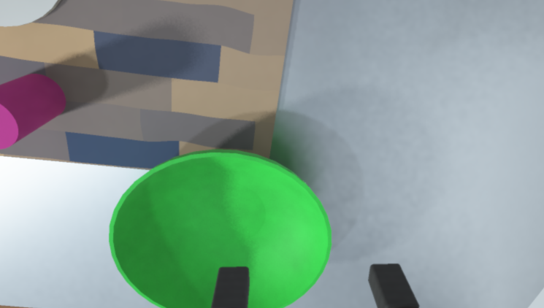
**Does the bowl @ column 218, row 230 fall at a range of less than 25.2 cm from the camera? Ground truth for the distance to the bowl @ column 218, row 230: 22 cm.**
Yes

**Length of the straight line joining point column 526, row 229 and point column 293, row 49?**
22.2 cm

